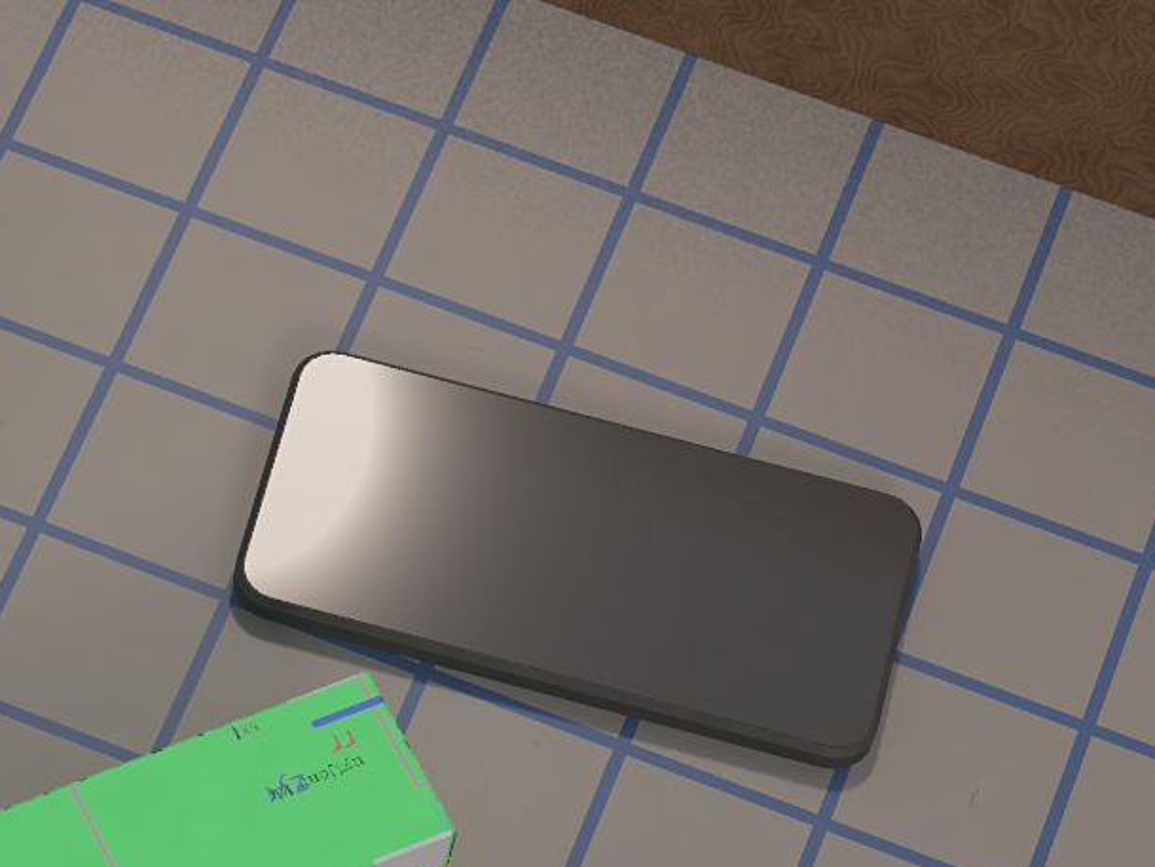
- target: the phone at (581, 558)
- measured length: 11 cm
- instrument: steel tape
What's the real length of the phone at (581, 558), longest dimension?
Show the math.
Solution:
Real size ≈ 11.0 cm (as stated)
No estimate is needed, so the answer is 11.0 cm.
